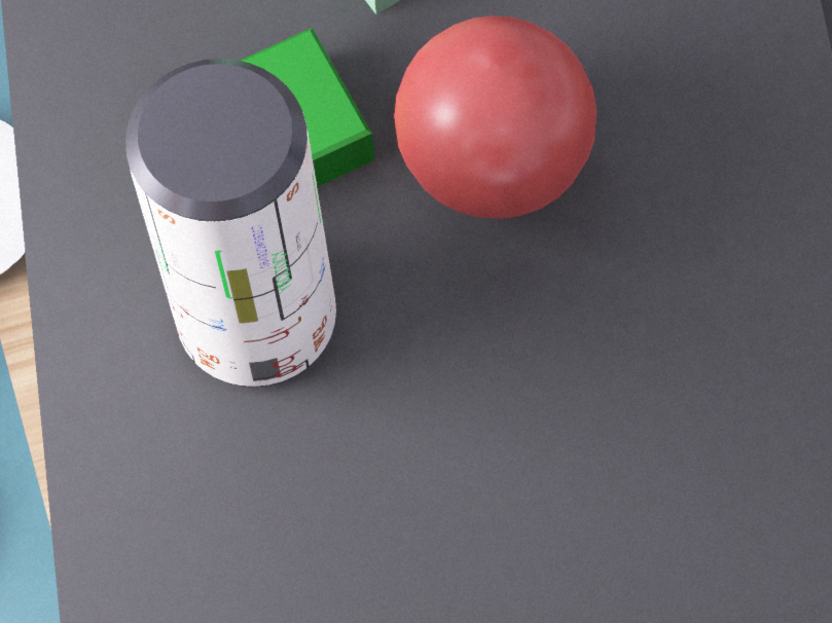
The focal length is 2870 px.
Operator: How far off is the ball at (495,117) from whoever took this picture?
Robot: About 0.916 meters
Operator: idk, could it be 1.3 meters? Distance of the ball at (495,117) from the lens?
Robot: About 0.916 meters
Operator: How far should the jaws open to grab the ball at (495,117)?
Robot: About 0.065 meters
